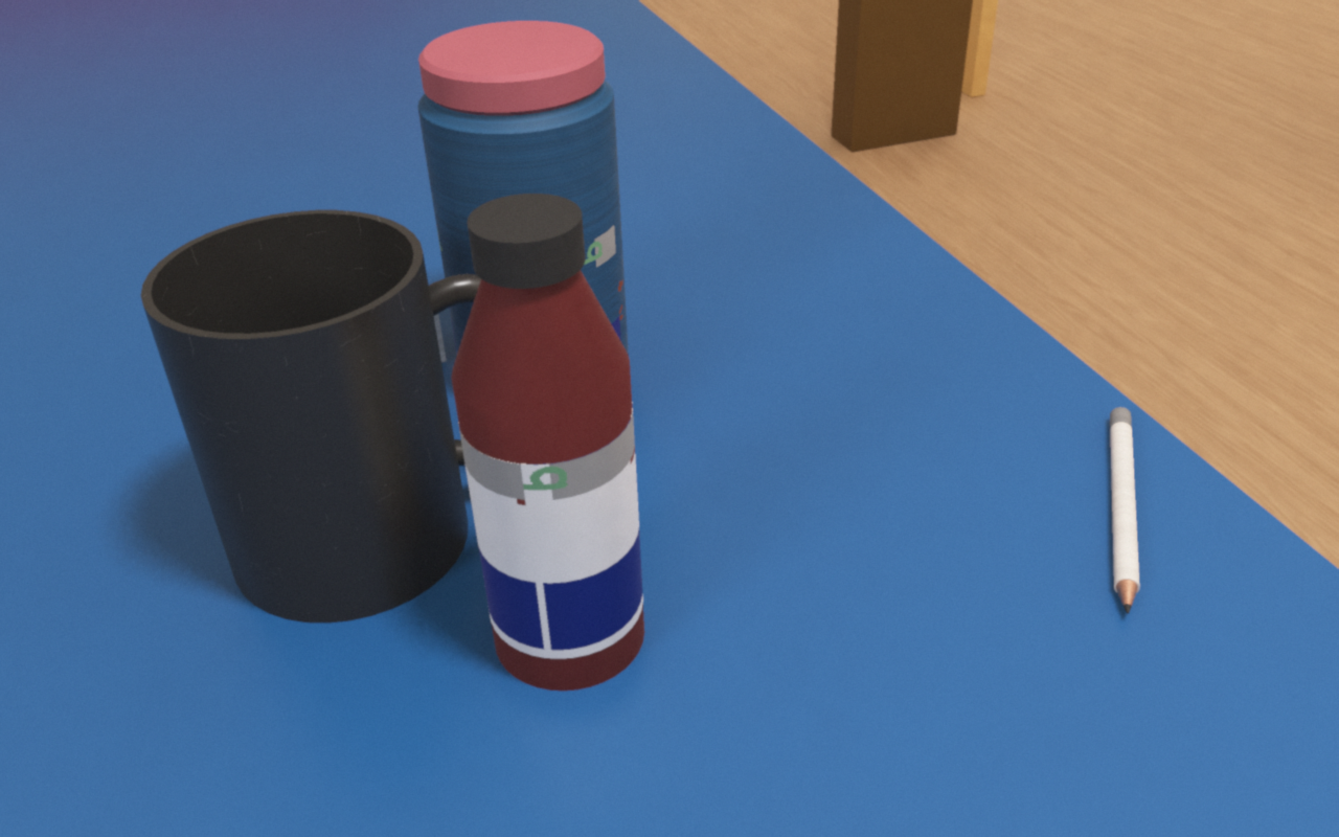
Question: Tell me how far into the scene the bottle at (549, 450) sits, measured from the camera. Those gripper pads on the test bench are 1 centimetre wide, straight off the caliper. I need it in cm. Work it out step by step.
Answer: Physical span ≈ 4.9 cm
Endpoints: (464, 455), (633, 428)
Apparent span = √((633 − 464)² + (455 − 428)²) = 171 px
Focal length ≈ 1140 px
Depth = focal length × physical span ÷ apparent span = 1140 × 4.9 ÷ 171 = 32.7 cm
